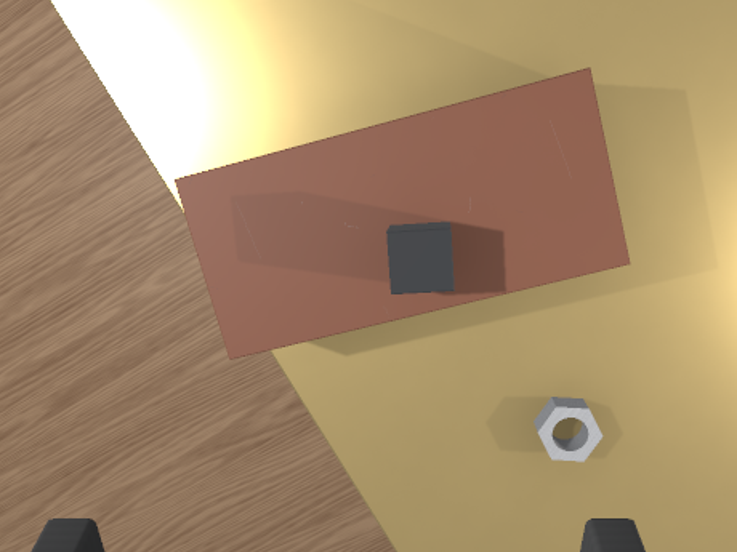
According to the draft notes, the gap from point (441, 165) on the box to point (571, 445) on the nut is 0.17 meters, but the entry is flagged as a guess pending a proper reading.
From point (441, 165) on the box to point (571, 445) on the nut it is 0.23 meters.
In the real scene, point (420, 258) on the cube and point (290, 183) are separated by 0.09 meters, point to point.
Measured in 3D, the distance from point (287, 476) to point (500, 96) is 1.04 meters.
